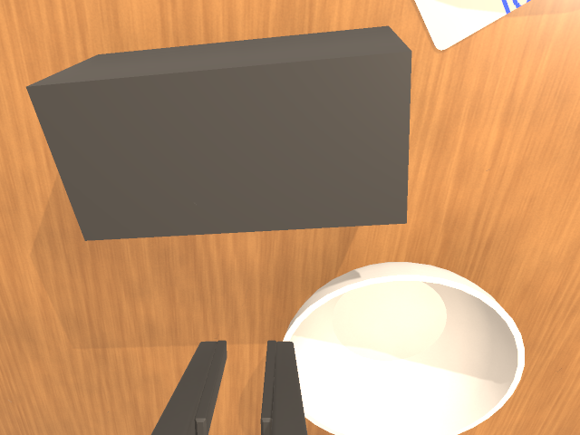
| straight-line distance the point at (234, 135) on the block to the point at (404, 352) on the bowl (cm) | 17.4 |
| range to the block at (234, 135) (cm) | 14.9 |
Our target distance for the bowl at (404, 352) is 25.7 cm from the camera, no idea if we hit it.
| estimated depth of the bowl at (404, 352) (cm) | 26 |
